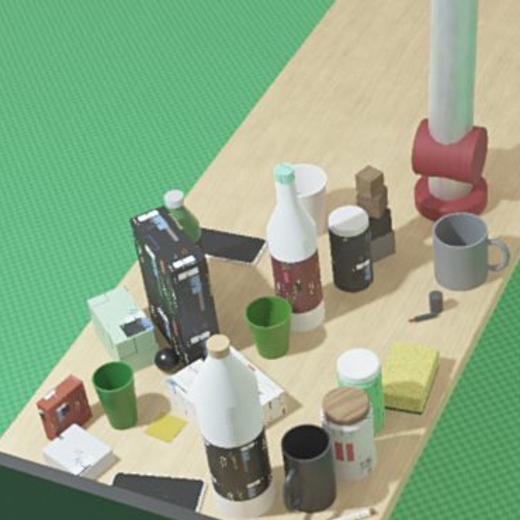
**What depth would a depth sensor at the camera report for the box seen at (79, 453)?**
Estimated at 2.16 m.

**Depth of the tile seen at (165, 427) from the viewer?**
It's roughly 2.21 m from the lens.

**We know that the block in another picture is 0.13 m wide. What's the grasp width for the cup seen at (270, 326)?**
It's about 0.06 m across.

